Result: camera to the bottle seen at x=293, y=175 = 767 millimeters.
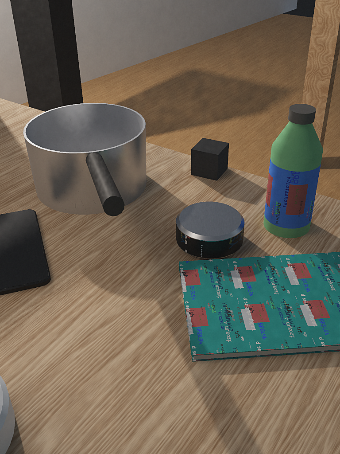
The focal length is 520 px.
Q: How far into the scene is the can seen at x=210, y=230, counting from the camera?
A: 777 millimeters
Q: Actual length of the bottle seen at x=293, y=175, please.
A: 209 millimeters
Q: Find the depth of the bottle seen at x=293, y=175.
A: 767 millimeters
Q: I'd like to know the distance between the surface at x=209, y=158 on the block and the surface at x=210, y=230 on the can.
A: 231 millimeters
